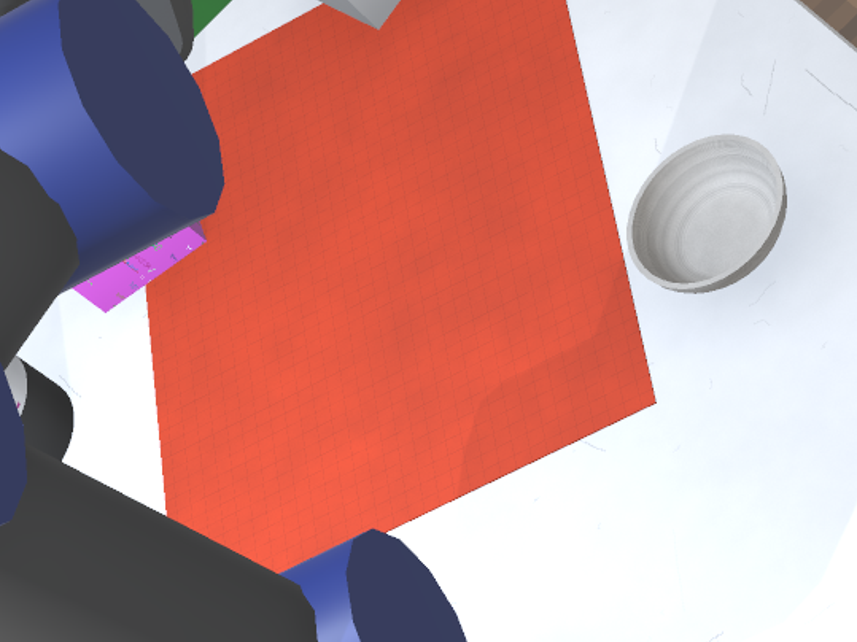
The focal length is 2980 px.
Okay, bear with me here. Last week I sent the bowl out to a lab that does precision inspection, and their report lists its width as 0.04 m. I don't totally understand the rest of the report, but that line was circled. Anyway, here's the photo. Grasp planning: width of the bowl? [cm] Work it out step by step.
True size ≈ 4.0 cm, as given
There's nothing to calculate: the width is 4.0 cm.
